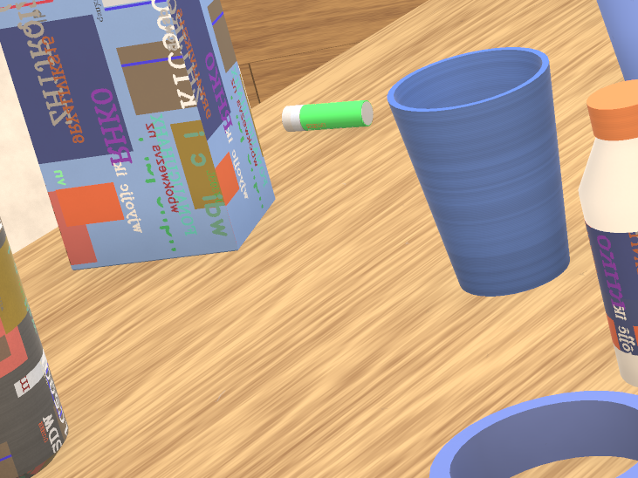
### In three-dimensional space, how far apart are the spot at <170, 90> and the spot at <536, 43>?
28.9 centimetres

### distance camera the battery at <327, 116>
138.9 centimetres

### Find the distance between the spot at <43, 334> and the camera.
122.7 centimetres

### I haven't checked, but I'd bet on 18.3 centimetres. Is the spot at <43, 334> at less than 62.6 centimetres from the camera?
no

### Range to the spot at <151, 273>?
126.5 centimetres

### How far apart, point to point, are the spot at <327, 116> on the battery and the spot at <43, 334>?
24 centimetres

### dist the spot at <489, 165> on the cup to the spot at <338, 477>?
16.9 centimetres

